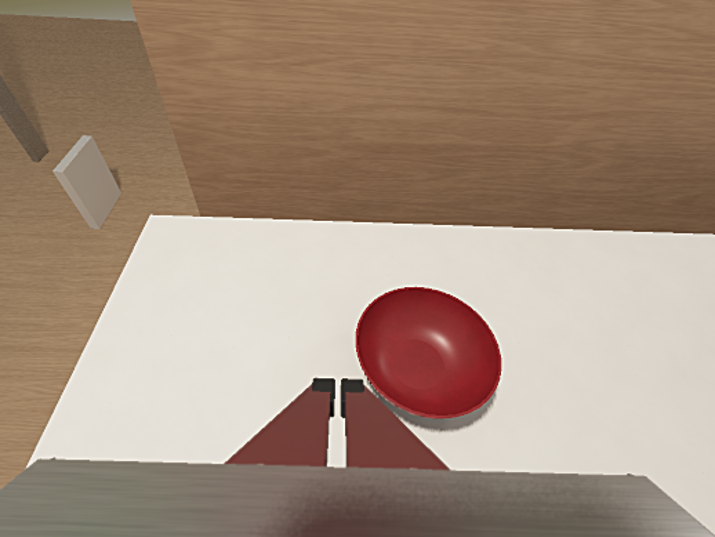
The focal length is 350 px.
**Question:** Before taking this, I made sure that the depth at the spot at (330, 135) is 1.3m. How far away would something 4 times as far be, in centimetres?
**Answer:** 520 cm.

